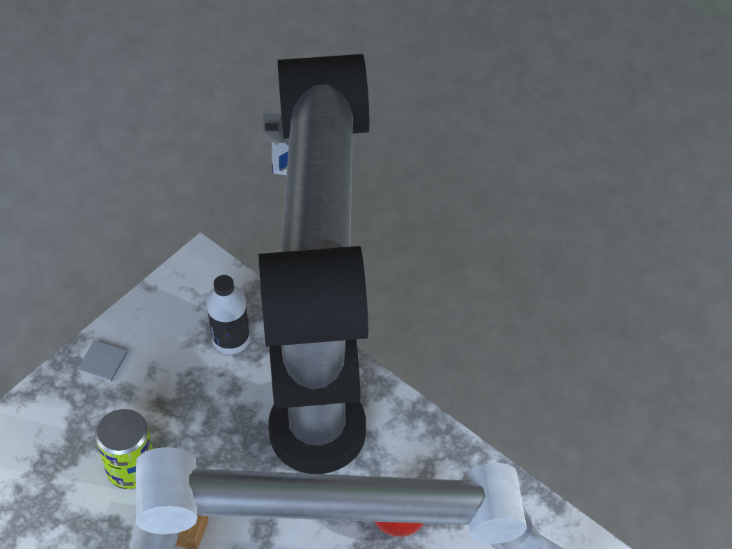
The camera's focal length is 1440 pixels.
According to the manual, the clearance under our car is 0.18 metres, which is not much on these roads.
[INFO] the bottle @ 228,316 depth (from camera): 2.15 metres.
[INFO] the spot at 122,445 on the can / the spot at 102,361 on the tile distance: 0.24 metres.
